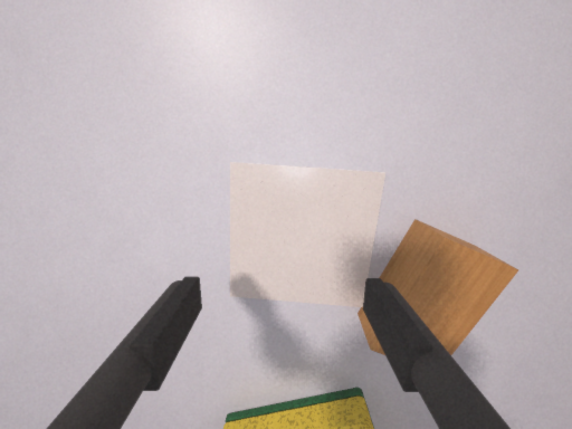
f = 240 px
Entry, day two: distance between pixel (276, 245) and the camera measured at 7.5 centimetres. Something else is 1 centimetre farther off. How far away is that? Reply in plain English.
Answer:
It works out to 8.5 centimetres.
